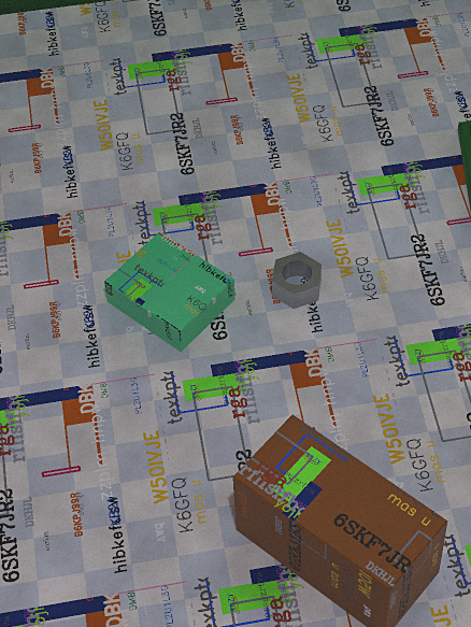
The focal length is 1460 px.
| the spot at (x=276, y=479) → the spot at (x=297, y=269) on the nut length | 24.8 cm. |
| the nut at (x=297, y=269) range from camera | 120.5 cm. |
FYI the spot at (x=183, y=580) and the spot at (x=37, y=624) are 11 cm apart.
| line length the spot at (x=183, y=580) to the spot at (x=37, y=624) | 11 cm. |
